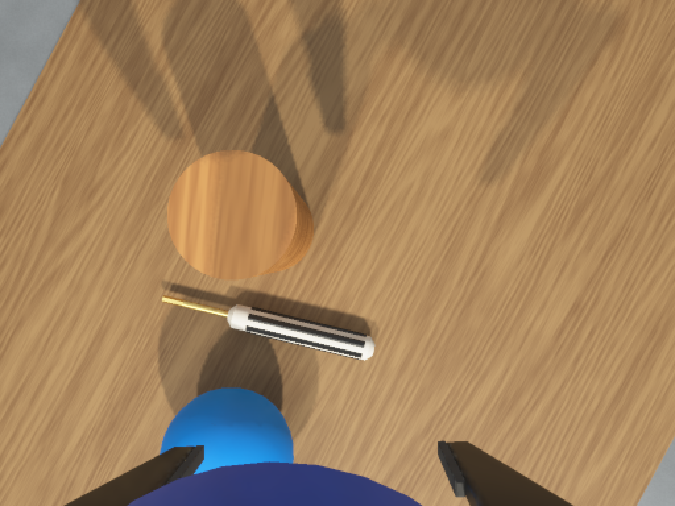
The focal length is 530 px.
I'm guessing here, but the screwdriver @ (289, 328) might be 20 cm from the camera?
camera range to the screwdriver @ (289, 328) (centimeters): 25
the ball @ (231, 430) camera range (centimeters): 21
